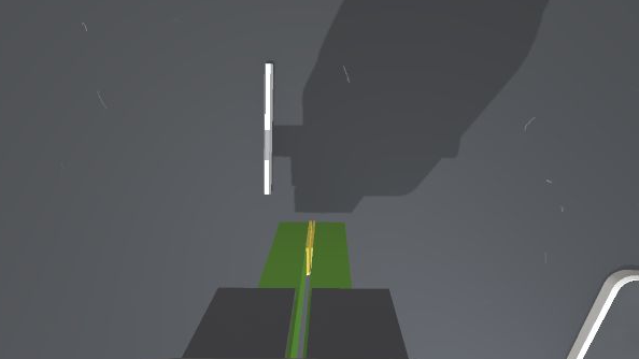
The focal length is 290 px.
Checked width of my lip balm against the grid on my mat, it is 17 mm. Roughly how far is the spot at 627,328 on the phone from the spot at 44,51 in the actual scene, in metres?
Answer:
The 3D distance between the spot at 627,328 on the phone and the spot at 44,51 comes to 0.338 metres.
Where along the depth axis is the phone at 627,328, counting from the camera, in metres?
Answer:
The depth of the phone at 627,328 is 0.166 metres.
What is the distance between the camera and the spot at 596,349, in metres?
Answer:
Along the camera's viewing axis, the spot at 596,349 is 0.172 metres out.
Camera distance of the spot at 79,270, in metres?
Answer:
The camera sees the spot at 79,270 at a depth of 0.174 metres.
